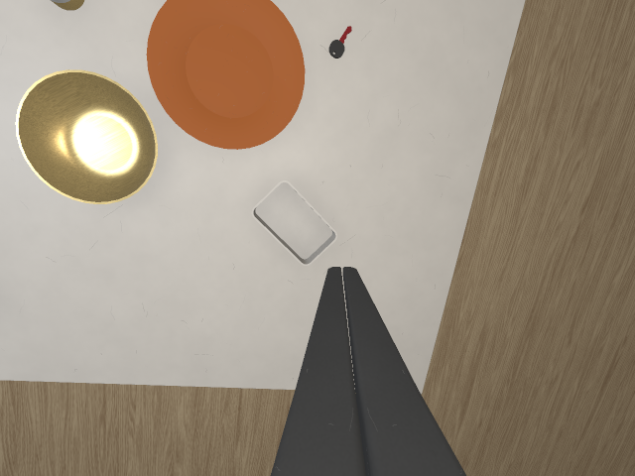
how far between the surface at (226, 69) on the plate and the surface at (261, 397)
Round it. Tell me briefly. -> About 127cm, straight-line.
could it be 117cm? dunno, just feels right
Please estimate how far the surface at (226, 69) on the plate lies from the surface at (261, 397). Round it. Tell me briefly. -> approx 127cm
